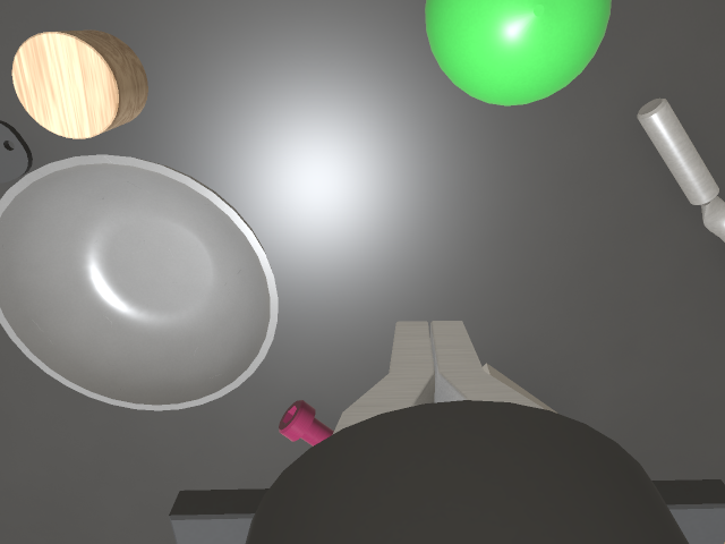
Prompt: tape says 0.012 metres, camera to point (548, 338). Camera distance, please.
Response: Roughly 0.25 metres. The 0.012 metres figure must have the wrong number or unit.

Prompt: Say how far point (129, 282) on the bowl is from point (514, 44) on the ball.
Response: The distance is about 0.184 metres.

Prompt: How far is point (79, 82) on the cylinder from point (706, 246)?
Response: Around 0.255 metres.

